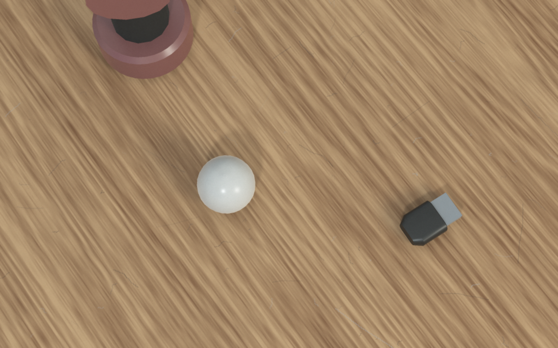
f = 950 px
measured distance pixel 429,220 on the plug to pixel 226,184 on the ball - 152 millimetres.
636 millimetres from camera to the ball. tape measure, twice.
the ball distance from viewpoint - 636 millimetres.
